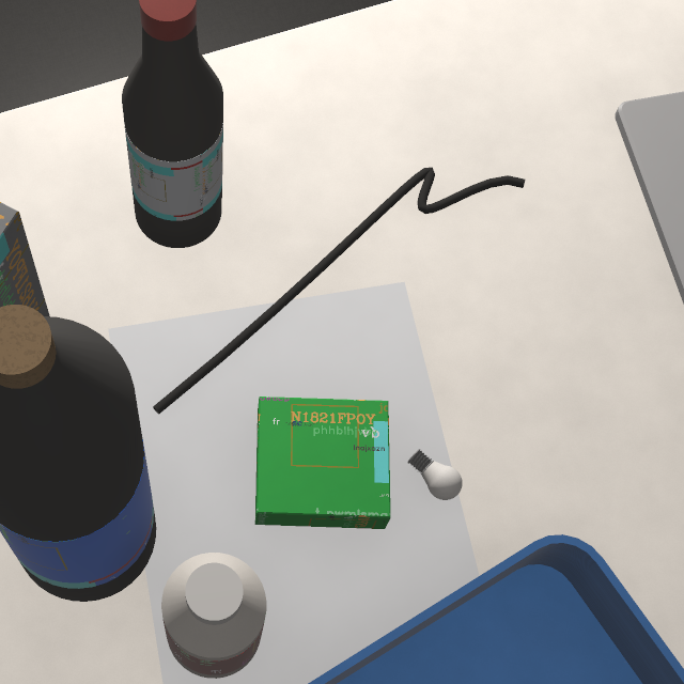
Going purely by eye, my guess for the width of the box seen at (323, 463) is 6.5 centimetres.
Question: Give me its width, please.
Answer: 8.1 centimetres

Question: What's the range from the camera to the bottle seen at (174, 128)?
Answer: 72.9 centimetres

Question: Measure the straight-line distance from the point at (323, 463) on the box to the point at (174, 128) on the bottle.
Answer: 22 centimetres

